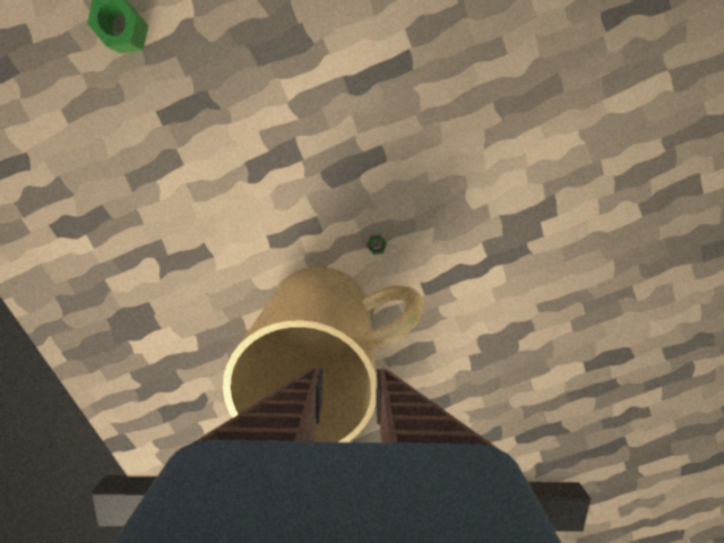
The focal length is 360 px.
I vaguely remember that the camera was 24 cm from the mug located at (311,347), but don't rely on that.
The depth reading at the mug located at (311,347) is 28 cm.
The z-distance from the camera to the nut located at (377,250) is 26 cm.
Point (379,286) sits 27 cm from the camera.
